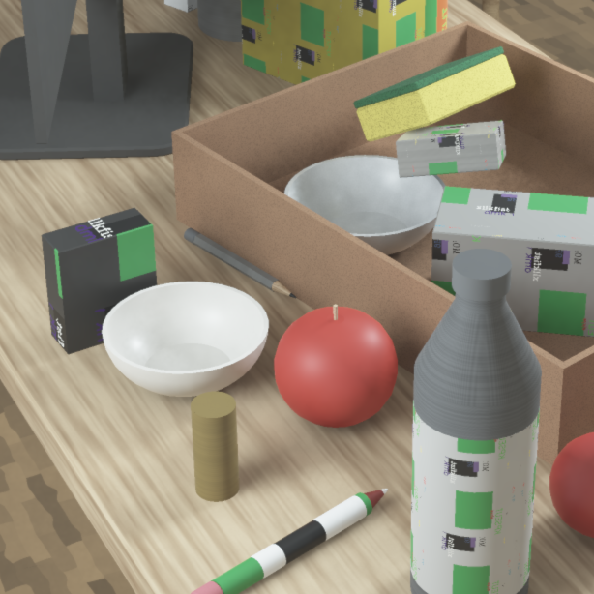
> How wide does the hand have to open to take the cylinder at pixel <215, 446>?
0.026 m
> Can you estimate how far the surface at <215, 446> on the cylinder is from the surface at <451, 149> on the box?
0.322 m
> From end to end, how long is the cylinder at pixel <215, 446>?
0.069 m
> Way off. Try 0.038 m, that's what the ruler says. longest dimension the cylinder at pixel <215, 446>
0.038 m
